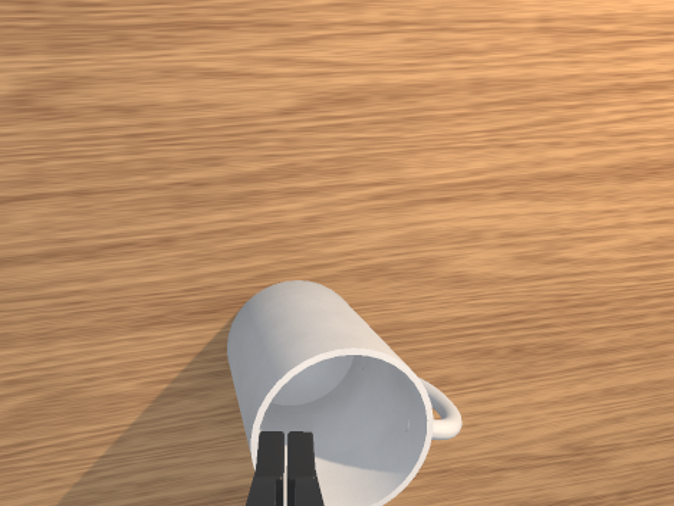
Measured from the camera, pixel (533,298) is 40 cm away.
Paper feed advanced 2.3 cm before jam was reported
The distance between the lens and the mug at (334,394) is 37 cm.
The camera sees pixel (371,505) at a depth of 27 cm.
